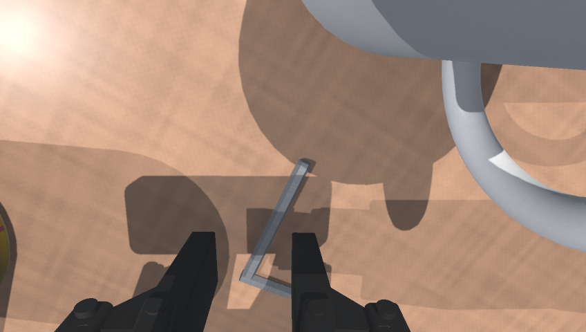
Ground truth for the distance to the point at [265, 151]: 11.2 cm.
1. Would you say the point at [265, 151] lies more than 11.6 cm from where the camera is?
no
